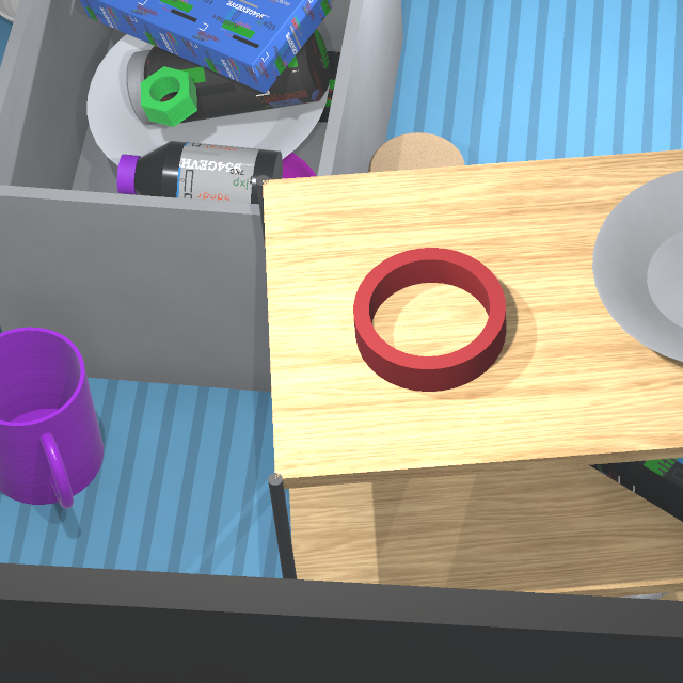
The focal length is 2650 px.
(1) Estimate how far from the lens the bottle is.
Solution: 6.5 feet.
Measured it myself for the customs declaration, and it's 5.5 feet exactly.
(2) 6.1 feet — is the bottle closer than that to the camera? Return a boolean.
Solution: True
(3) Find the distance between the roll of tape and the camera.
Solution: 4.7 feet.
